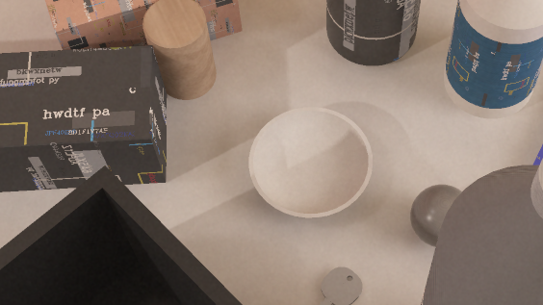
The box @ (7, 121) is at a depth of 656 mm.
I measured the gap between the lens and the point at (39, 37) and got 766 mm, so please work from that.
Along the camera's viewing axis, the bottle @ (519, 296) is 386 mm out.
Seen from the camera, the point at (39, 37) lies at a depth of 766 mm.
